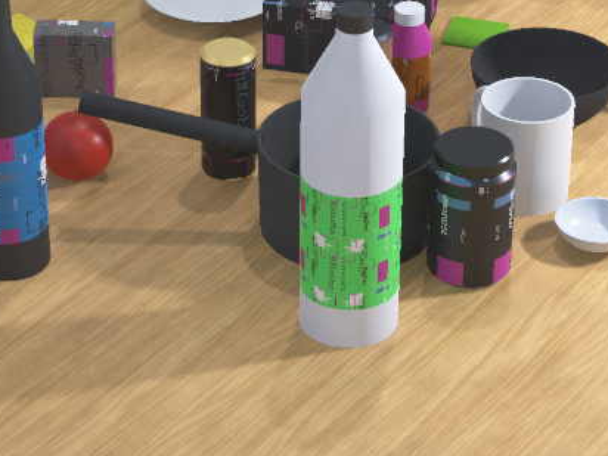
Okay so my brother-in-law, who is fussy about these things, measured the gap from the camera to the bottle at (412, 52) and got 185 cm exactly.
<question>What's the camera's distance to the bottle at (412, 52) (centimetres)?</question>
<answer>185 cm</answer>
